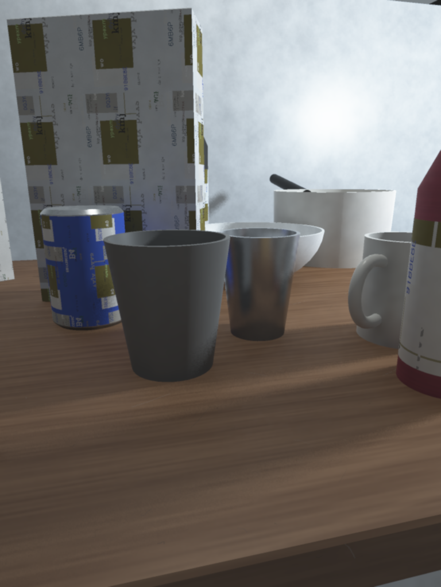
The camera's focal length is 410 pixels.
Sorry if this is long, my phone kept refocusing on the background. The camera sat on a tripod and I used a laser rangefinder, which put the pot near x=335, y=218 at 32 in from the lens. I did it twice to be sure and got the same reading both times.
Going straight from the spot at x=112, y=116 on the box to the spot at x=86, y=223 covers 6.6 in.
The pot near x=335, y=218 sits 32 in from the camera.
